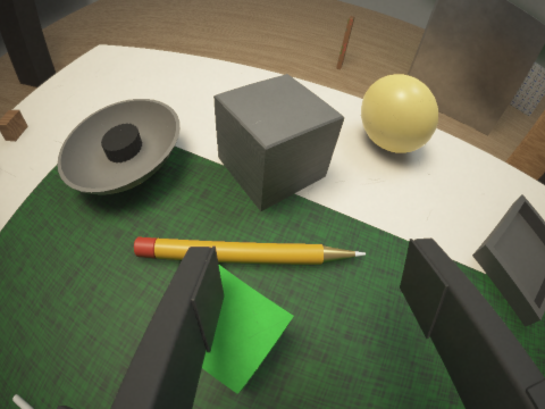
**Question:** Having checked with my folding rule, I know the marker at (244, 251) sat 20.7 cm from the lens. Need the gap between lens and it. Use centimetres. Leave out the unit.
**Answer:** 20.7

